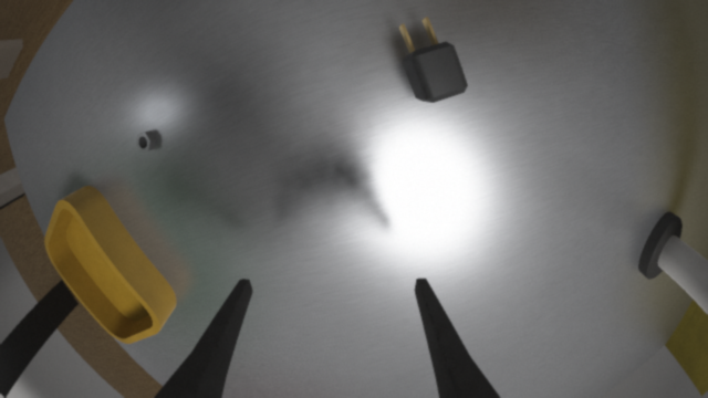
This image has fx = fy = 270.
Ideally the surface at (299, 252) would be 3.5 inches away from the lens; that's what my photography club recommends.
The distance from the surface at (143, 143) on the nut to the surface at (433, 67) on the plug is 7.1 inches.
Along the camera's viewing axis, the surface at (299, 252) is 6.9 inches out.
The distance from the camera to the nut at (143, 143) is 5.5 inches.
